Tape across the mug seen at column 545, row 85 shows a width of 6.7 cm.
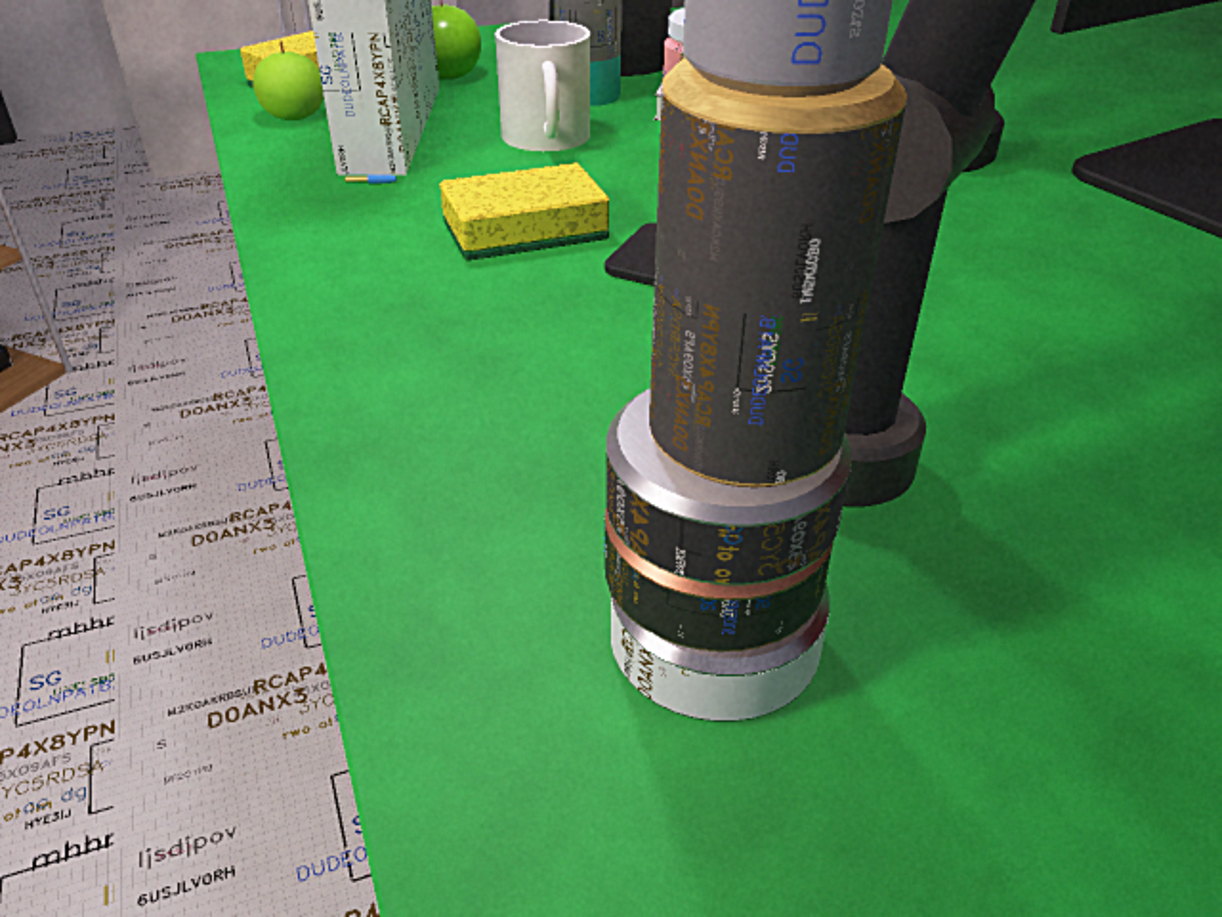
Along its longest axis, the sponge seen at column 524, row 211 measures 10.3 cm.
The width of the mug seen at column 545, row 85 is 6.7 cm.
